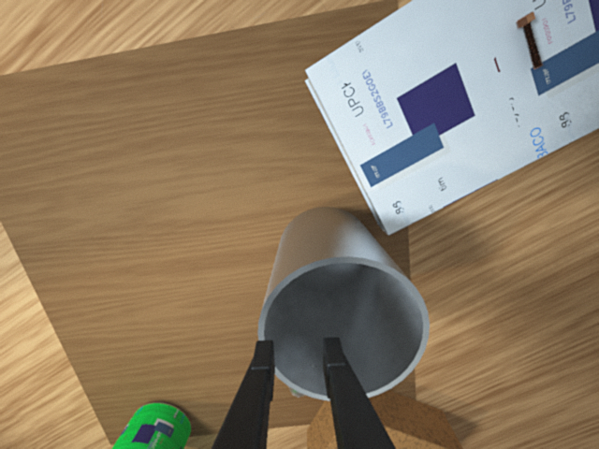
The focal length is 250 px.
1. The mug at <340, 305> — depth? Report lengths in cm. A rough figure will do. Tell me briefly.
It's roughly 21 cm from the lens.
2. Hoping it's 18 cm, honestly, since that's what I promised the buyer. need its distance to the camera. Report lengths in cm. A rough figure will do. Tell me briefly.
Around 21 cm.
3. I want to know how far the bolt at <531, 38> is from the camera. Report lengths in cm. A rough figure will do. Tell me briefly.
Depth: 16 cm.
